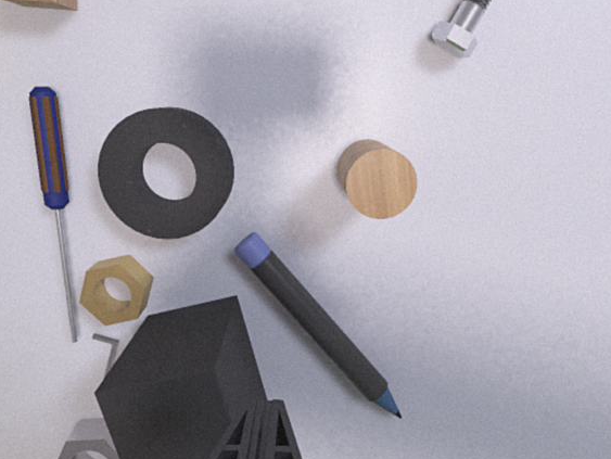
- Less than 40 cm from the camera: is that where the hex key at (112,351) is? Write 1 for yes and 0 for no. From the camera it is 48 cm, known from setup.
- 0
